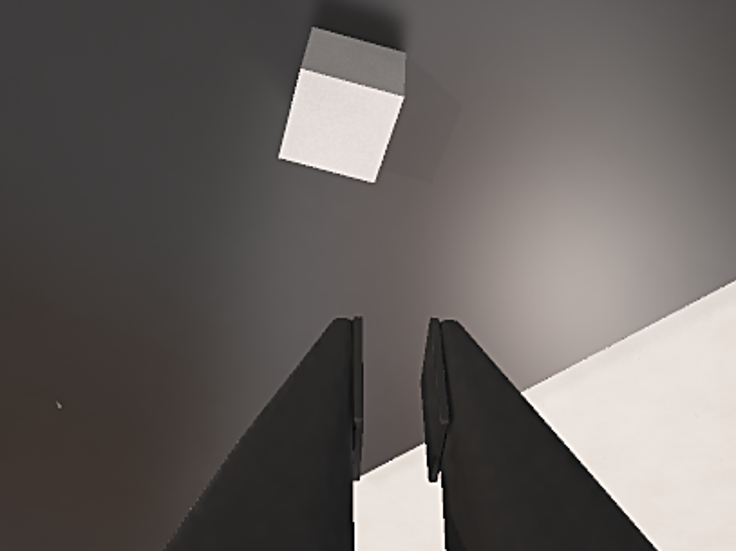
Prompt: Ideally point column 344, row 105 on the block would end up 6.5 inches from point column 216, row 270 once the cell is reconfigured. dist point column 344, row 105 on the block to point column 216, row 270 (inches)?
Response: 4.2

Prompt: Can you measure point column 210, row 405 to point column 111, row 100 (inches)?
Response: 6

